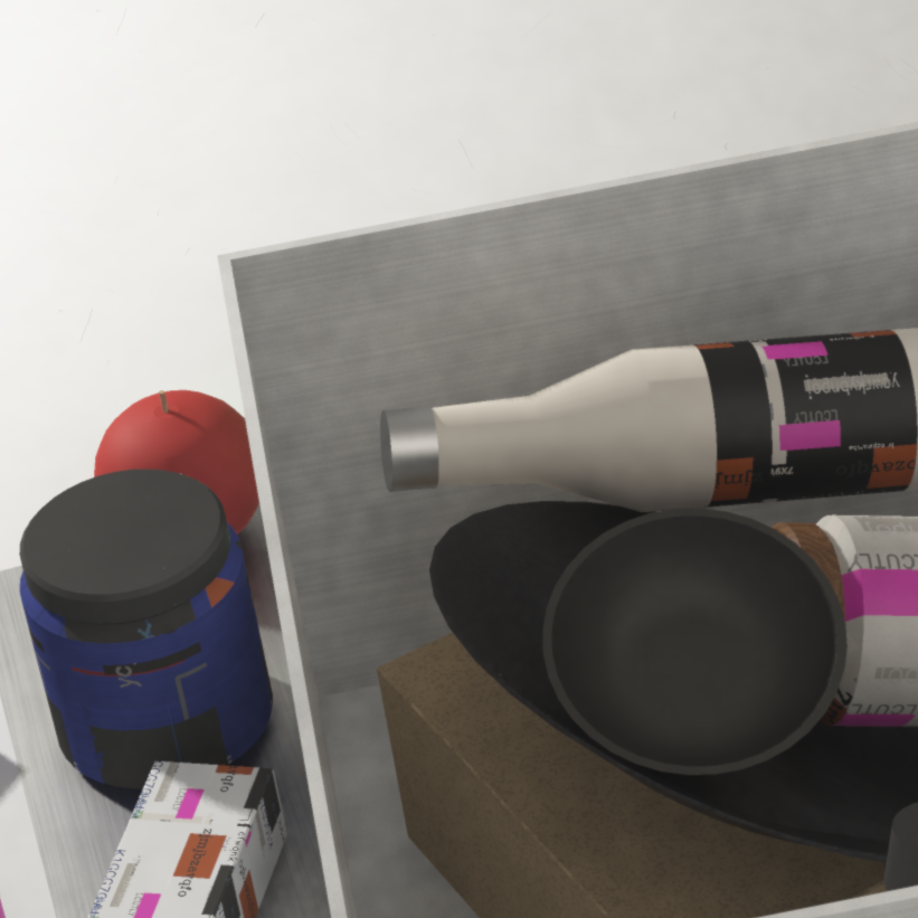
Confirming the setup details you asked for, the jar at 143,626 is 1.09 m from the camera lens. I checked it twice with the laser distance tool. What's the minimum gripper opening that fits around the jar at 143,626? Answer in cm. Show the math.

Depth = 109.0 cm, as given
Edges: (36, 654), (251, 598)
Apparent size = sqrt((251 - 36)^2 + (654 - 598)^2) = 222 px
Focal length ≈ 3710 px
Physical size = depth * apparent size / focal length = 109.0 * 222 / 3710 = 6.5 cm
